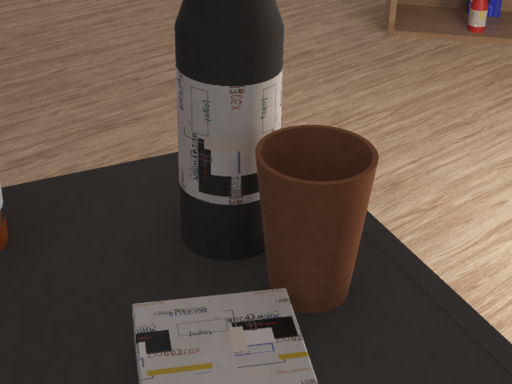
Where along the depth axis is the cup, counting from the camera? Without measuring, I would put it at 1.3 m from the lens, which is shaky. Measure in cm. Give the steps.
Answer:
True size: about 10.5 cm
Edge pixels: (317, 125), (317, 312)
Size in pixels = 312 - 125 = 187 px
Focal length: about 910 px
Depth = focal length * true size / size in pixels = 910 * 10.5 / 187 = 51.1 cm
